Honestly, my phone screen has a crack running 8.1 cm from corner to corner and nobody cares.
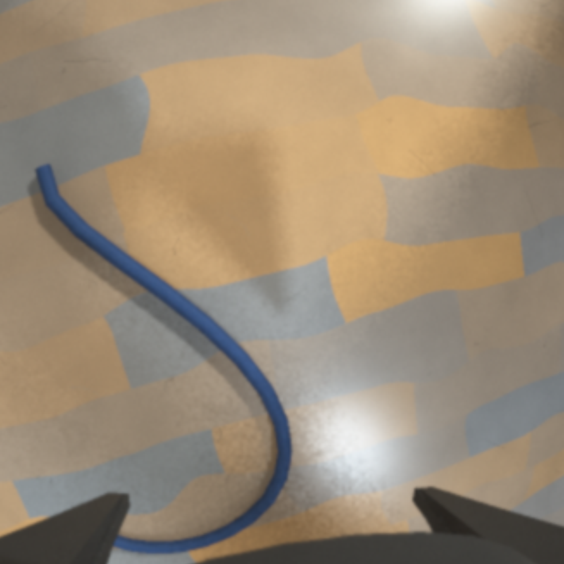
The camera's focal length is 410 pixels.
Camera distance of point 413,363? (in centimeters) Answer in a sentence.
It's 15.8 centimetres away.
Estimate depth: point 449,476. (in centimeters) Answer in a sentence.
It's about 17.1 centimetres away.
